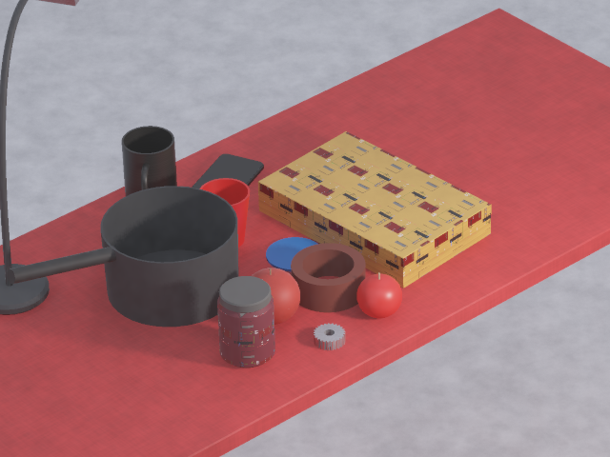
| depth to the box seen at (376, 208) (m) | 4.7 |
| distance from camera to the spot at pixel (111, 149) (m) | 6.55 |
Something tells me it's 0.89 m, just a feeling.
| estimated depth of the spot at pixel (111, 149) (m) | 6.55 |
